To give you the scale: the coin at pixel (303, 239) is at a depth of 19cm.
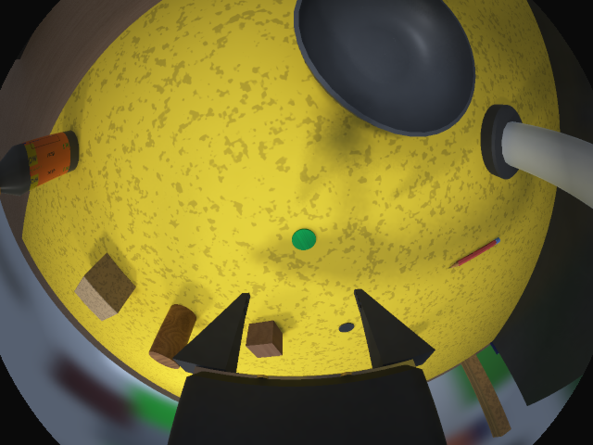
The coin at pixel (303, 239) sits 19cm from the camera.
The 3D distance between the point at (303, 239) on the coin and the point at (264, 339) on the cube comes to 14cm.
